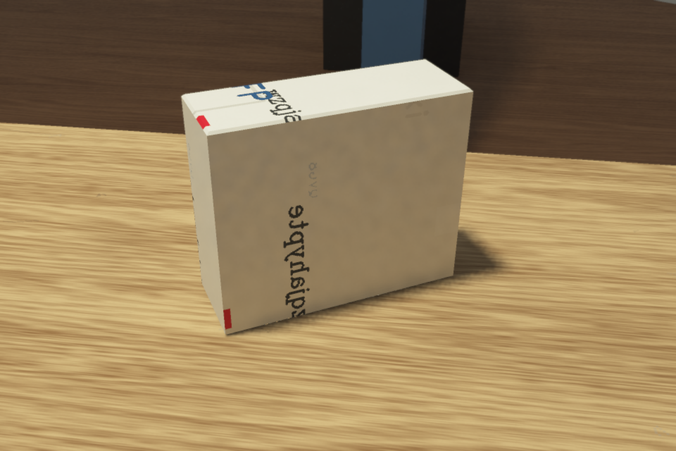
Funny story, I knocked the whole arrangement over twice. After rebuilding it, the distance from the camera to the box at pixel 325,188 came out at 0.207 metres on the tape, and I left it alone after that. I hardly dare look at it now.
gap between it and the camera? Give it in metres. Depth: 0.207 metres.
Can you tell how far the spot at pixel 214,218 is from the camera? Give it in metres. The depth is 0.198 metres.
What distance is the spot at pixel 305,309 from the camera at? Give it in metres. 0.226 metres from the camera.
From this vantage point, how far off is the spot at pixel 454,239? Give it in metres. Depth: 0.237 metres.
